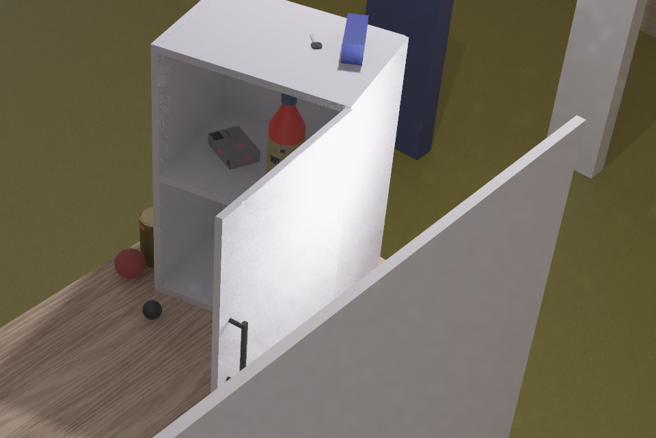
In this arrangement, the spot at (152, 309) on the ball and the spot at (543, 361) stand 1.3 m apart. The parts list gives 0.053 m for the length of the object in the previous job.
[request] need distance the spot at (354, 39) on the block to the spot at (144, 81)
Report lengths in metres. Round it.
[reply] 2.1
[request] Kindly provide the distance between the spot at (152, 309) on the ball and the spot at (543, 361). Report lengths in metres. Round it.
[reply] 1.3
